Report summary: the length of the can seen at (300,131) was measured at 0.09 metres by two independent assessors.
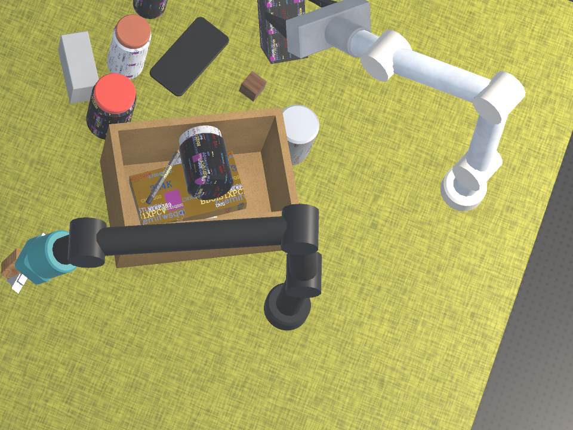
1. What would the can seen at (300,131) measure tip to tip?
0.09 metres
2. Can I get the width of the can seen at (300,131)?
approximately 0.06 metres
